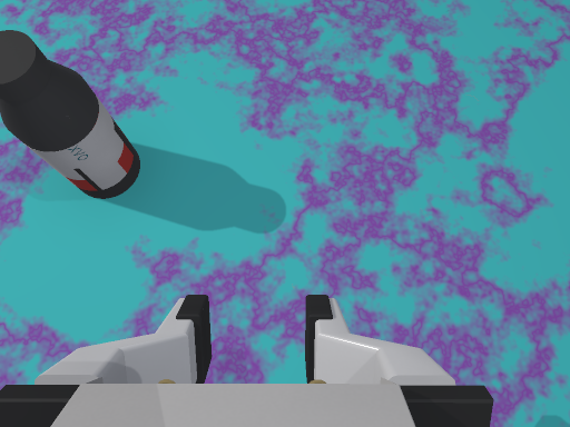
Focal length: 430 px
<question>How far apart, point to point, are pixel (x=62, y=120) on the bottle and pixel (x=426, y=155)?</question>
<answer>233 millimetres.</answer>
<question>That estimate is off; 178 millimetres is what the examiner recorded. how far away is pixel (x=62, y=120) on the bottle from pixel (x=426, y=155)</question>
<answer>178 millimetres.</answer>
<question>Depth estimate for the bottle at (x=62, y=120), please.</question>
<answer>170 millimetres.</answer>
